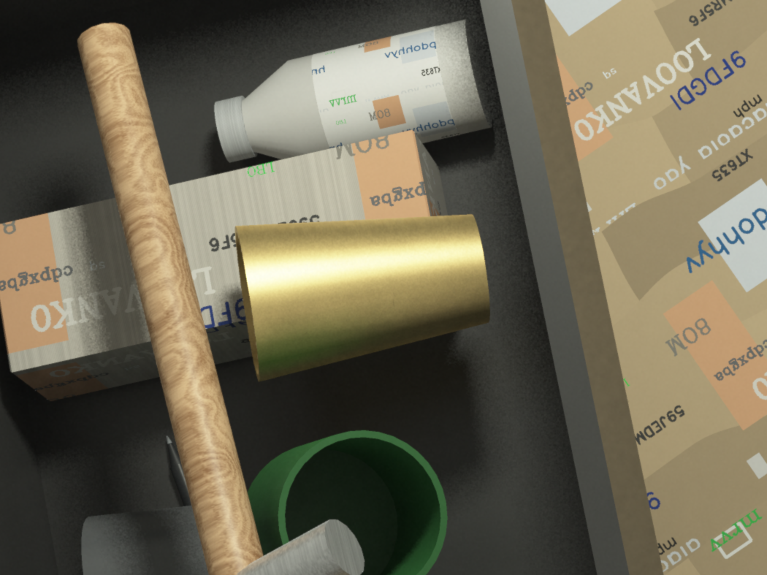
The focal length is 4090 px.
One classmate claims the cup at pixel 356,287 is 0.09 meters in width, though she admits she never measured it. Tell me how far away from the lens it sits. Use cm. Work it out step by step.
True size ≈ 6.0 cm
Edge pixels: (354, 220), (374, 351)
Apparent size = √((374 − 354)² + (351 − 220)²) = 133 px
Depth = focal length × true size ÷ apparent size = 4090 × 6.0 ÷ 133 = 184.5 cm
